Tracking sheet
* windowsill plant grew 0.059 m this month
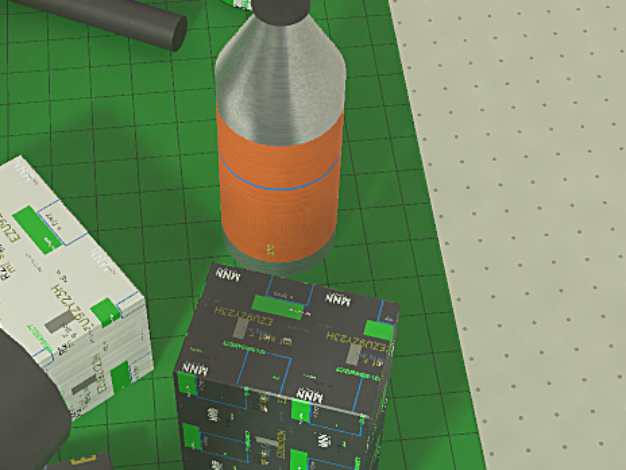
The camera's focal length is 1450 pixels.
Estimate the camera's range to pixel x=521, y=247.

1.668 m

